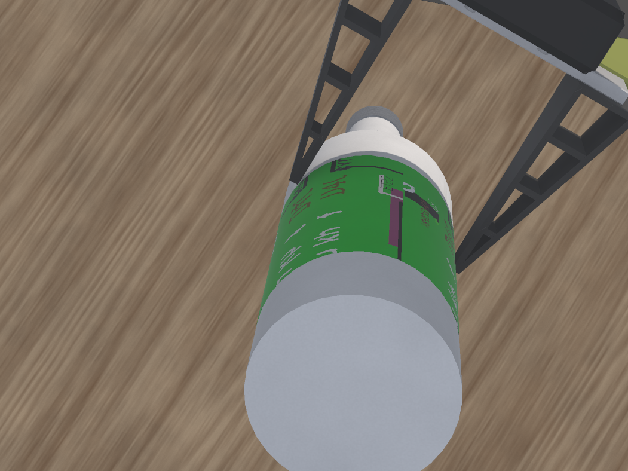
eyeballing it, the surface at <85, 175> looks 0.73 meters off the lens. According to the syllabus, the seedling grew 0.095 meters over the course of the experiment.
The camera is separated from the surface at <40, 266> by 1.598 meters.
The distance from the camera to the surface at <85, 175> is 1.621 meters.
